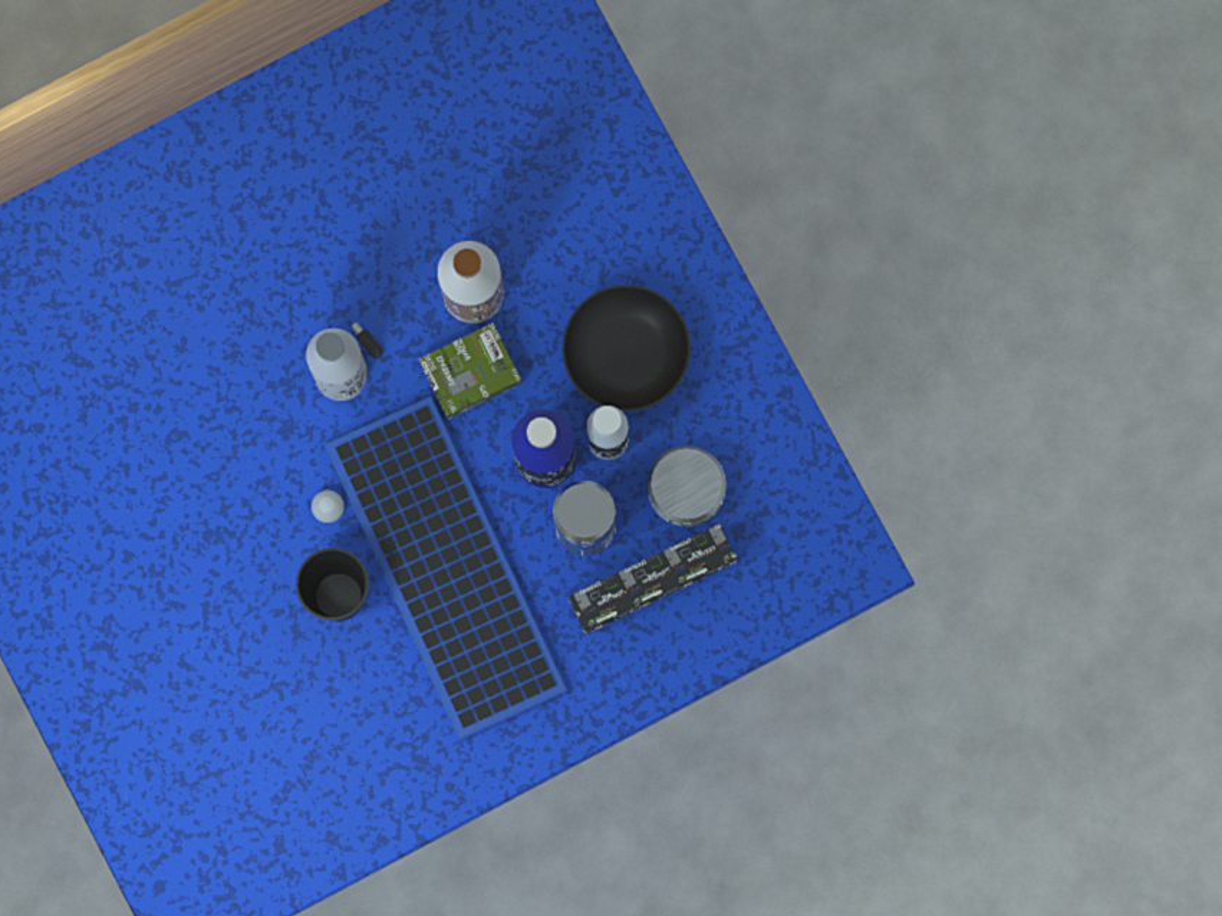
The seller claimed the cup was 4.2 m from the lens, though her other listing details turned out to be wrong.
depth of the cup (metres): 5.1
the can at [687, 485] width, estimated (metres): 0.08
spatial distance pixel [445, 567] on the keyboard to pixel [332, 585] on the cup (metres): 0.13
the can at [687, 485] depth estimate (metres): 5.07
